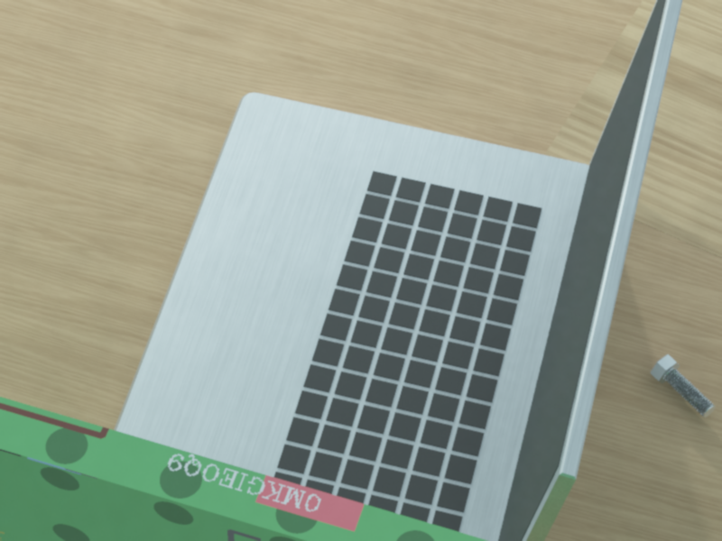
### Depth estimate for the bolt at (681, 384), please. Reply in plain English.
Depth: 1183 mm.

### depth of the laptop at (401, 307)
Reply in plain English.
Approximately 1208 mm.

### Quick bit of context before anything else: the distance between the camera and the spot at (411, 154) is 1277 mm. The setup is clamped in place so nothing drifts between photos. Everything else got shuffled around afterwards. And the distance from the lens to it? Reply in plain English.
The camera is 1277 mm from the spot at (411, 154).

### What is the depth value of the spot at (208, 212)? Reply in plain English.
1246 mm from the camera.

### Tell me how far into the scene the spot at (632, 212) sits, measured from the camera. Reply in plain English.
989 mm.

